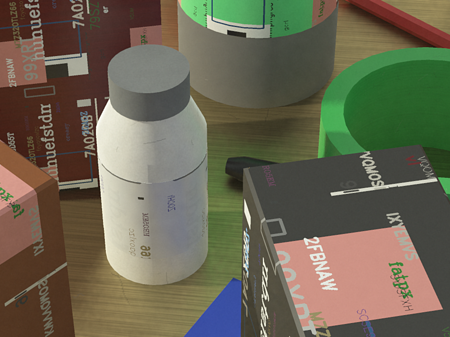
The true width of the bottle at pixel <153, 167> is 4 centimetres.
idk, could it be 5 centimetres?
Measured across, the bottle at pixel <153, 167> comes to 4 centimetres.
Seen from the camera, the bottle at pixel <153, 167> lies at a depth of 46 centimetres.
